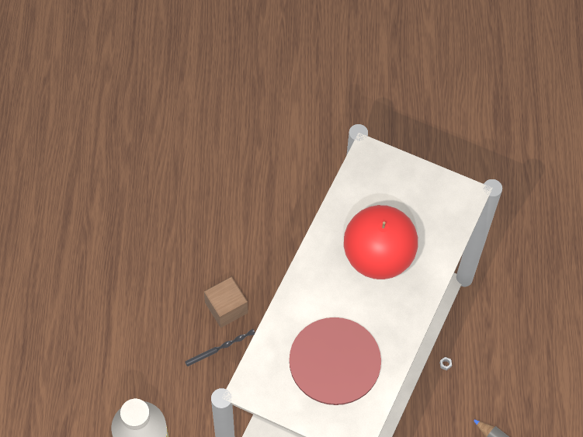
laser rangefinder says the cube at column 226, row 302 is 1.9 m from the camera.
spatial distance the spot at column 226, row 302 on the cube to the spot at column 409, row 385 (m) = 0.27
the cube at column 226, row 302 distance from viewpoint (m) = 1.9
